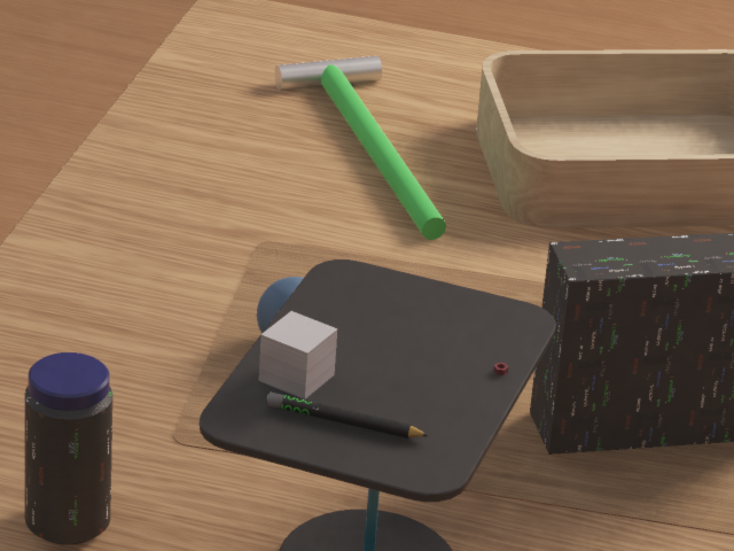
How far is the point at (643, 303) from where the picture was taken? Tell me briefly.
Roughly 7.3 ft.
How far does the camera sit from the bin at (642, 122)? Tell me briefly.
9.2 ft or so.
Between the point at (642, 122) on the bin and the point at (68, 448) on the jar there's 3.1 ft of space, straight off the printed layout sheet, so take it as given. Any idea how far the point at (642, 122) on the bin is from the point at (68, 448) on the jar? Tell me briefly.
It comes to 3.1 ft.
